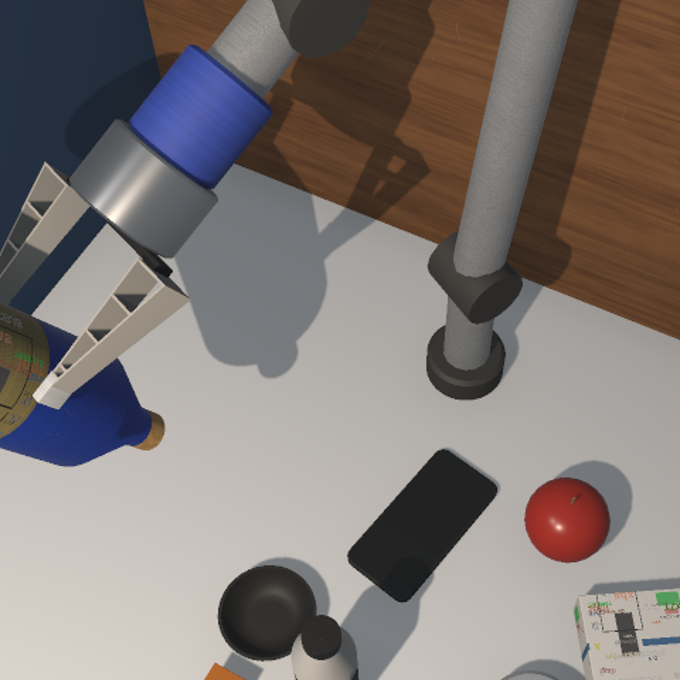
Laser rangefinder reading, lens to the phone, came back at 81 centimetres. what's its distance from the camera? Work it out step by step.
Distance = 81.0 cm, as given
No estimate is needed, so the answer is 81.0 cm.
